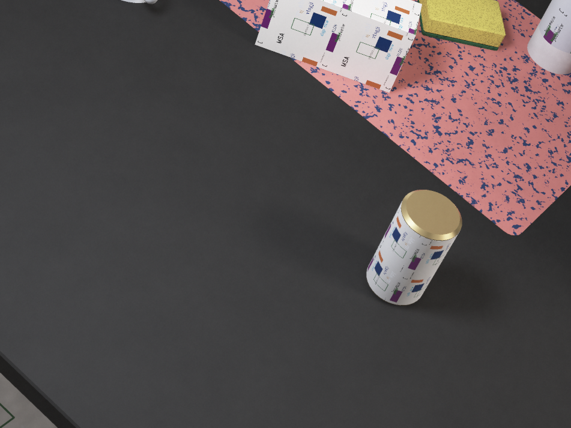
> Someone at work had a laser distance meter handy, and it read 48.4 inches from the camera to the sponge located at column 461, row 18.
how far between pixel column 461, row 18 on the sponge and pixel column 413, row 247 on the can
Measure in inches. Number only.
15.7
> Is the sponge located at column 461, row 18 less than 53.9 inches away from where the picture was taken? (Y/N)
Y.
